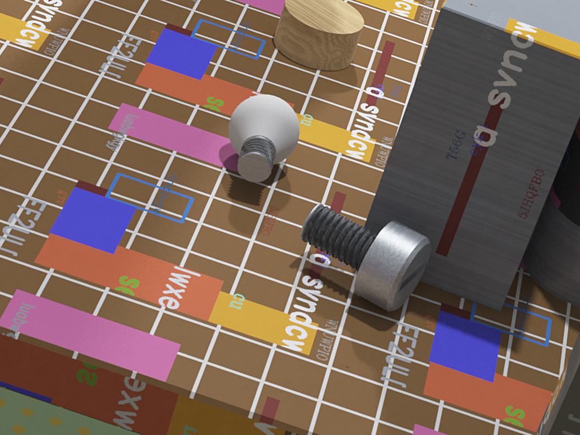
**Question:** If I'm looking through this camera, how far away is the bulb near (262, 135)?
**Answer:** 96.6 cm.

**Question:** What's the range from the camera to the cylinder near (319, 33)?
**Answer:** 108.2 cm.

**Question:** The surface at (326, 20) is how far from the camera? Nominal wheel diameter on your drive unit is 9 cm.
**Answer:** 109.3 cm.

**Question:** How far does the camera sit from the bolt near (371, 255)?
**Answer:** 89.9 cm.

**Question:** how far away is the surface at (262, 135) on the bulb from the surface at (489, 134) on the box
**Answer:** 12.2 cm.

